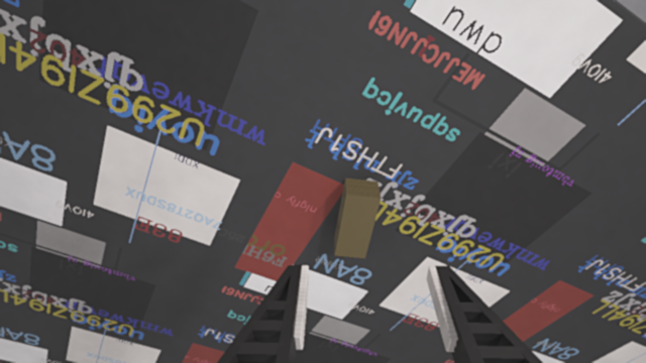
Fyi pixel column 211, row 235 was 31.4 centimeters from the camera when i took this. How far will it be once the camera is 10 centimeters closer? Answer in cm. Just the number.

21.4

